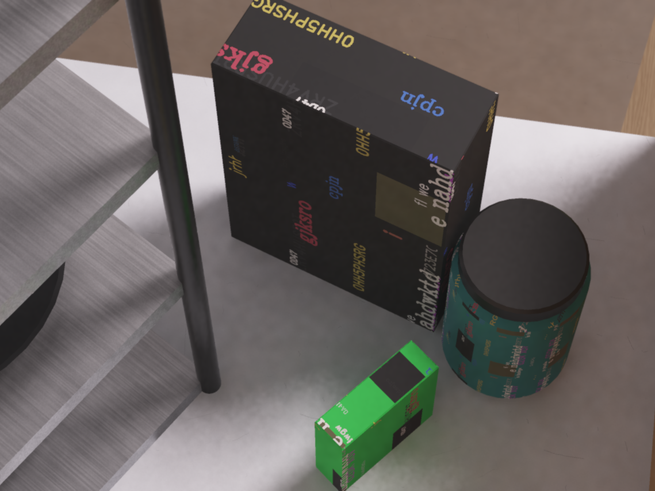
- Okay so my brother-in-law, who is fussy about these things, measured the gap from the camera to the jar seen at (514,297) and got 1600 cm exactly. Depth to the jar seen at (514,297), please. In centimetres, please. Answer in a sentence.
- About 97.1 cm, going by the photo. Is 1600 cm a typo?
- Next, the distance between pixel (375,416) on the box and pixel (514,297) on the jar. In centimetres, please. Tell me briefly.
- Around 11 cm, point to point.
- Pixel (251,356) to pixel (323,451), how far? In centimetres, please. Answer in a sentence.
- It's about 10.6 cm.
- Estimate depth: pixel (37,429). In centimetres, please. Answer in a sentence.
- Pixel (37,429) sits about 90.2 cm away.
